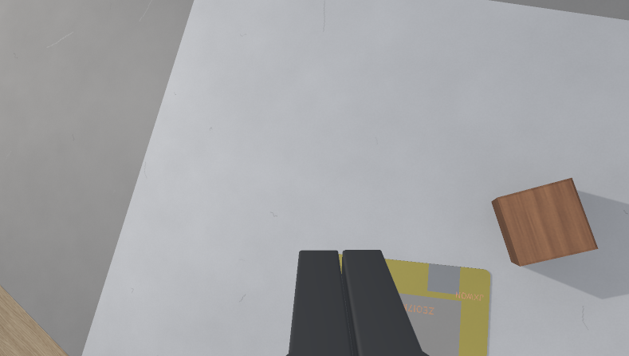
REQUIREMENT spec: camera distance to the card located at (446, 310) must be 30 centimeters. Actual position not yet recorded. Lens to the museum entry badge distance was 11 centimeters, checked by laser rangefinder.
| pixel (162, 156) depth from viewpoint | 29 centimeters |
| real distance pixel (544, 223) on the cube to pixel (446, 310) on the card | 7 centimeters |
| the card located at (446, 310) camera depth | 23 centimeters |
